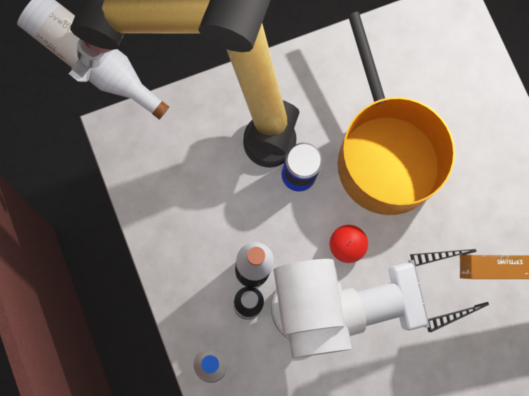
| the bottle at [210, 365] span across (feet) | 0.2 |
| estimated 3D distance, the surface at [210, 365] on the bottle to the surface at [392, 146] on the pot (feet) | 1.8 |
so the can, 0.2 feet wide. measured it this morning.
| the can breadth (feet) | 0.2 |
